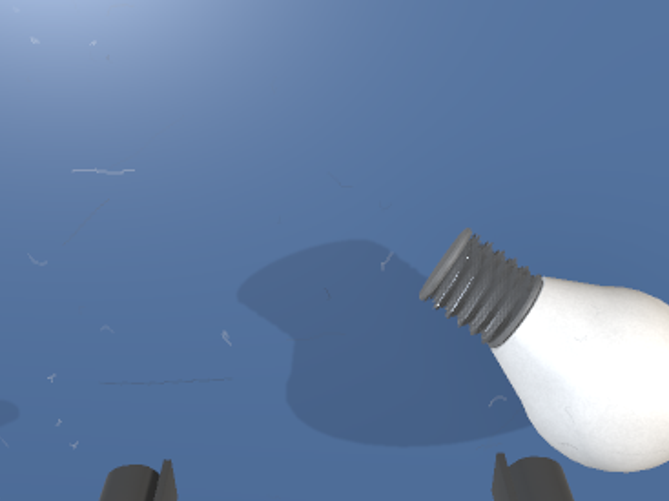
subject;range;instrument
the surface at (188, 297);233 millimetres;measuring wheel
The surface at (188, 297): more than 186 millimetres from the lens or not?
yes
